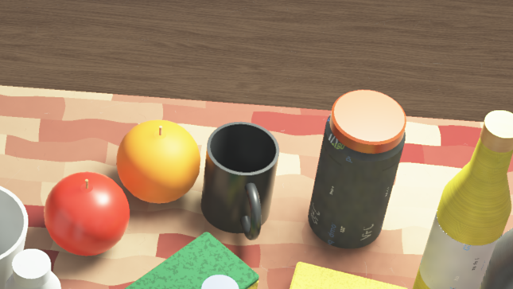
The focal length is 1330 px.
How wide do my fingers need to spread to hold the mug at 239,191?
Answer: Approx. 6.4 cm.
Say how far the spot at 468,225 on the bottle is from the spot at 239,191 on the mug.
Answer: Approx. 22 cm.
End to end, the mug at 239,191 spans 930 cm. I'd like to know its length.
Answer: Roughly 10.4 cm. The 930 cm figure must have the wrong number or unit.
